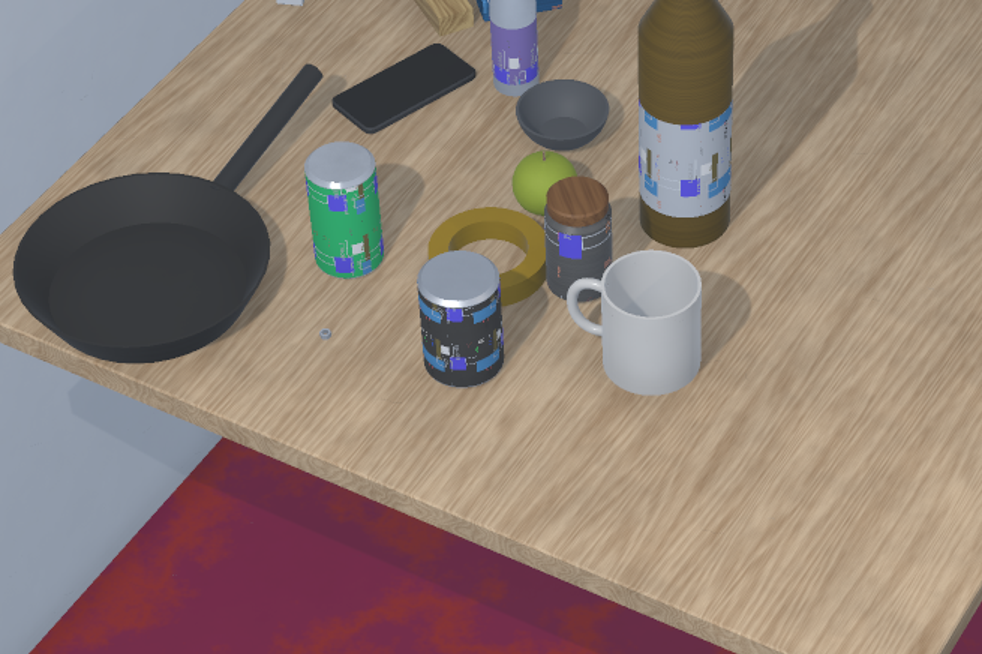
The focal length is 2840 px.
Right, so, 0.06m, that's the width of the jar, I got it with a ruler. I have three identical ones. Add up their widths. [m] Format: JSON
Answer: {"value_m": 0.18}
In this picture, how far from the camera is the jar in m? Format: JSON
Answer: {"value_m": 2.63}
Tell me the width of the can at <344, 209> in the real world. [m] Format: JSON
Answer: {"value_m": 0.06}
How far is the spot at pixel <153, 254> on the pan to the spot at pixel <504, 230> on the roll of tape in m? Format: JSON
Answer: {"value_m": 0.34}
